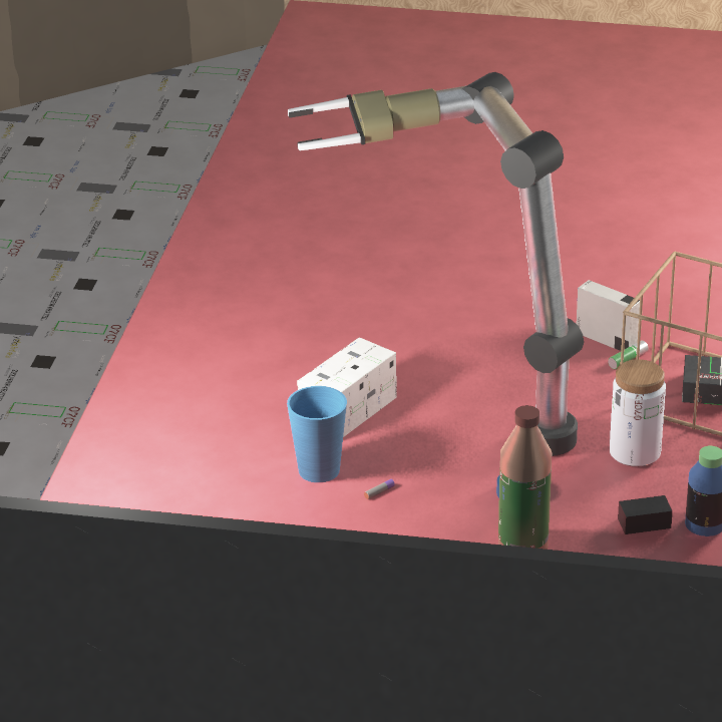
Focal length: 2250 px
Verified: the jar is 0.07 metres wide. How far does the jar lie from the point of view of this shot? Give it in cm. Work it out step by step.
Actual span = 7.0 cm (from the question)
Edge pixels: (612, 411), (663, 414)
Span in pixels = √((663 − 612)² + (414 − 411)²) = 51 px
Distance from the camera = focal length × actual span ÷ span in pixels = 2250 × 7.0 ÷ 51 = 308.8 cm
